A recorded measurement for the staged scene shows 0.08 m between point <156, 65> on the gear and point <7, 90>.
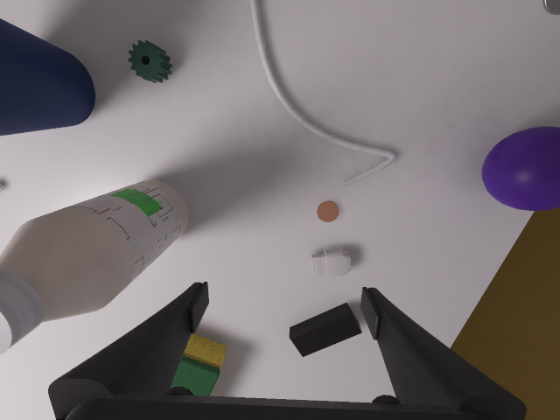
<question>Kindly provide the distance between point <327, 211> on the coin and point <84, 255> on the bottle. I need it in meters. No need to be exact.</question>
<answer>0.16 m</answer>
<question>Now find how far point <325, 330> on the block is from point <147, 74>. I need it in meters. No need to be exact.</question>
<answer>0.25 m</answer>
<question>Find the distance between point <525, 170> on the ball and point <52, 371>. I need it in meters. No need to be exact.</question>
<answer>0.47 m</answer>
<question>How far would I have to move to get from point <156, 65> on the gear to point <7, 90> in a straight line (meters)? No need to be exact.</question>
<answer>0.08 m</answer>
